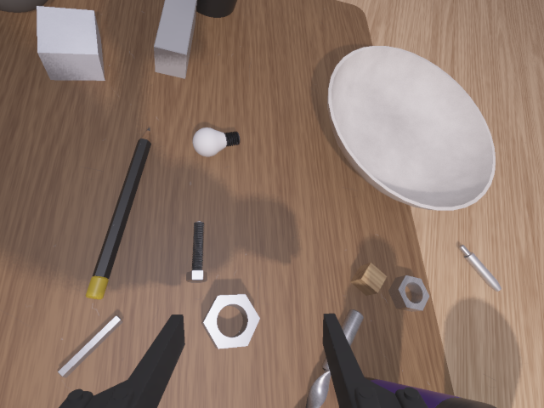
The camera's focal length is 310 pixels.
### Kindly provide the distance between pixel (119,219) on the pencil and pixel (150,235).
The straight-line distance between pixel (119,219) on the pencil and pixel (150,235) is 0.024 m.

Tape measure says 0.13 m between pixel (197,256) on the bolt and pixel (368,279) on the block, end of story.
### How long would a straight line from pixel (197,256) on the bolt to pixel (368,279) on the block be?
A string stretched from pixel (197,256) on the bolt to pixel (368,279) on the block would measure 0.13 m.

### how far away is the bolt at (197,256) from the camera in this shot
The range from the camera to the bolt at (197,256) is 0.218 m.

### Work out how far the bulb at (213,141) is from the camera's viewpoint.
The bulb at (213,141) sits 0.243 m from the camera.

